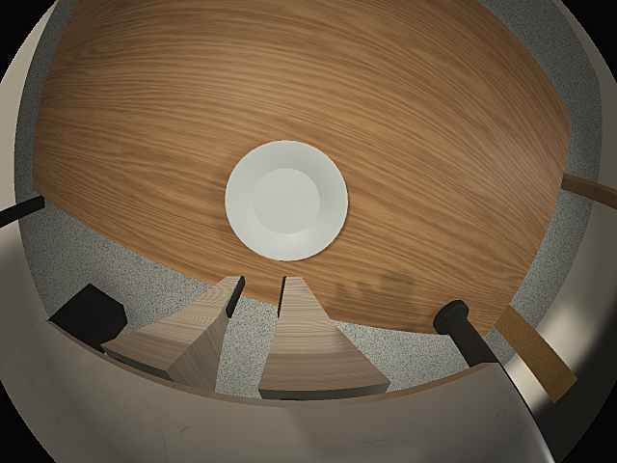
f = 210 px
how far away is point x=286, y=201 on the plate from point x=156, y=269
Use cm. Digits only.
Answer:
148.9
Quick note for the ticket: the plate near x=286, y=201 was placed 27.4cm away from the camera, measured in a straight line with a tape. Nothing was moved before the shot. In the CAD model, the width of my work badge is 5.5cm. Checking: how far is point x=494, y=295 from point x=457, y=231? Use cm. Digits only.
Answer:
25.6
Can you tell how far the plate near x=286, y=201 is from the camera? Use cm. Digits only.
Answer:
27.4
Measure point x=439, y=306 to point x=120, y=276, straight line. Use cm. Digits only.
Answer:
202.3
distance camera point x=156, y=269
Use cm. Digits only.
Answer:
121.7
